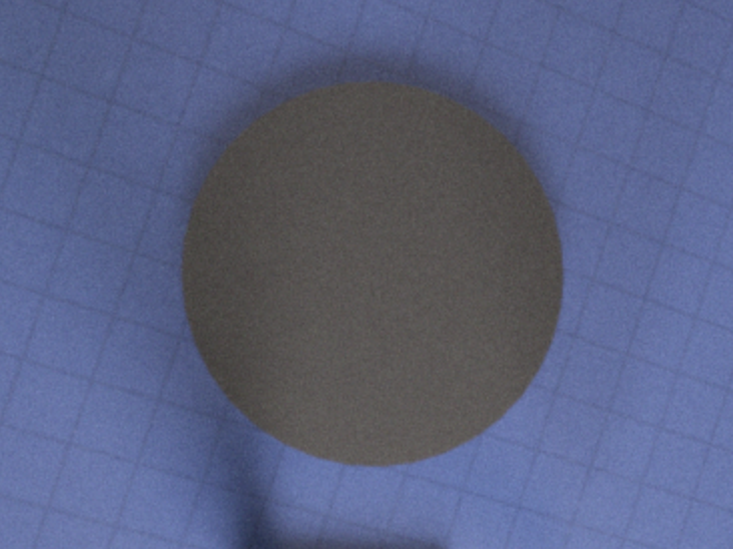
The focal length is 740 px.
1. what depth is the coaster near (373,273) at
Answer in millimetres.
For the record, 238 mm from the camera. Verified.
238
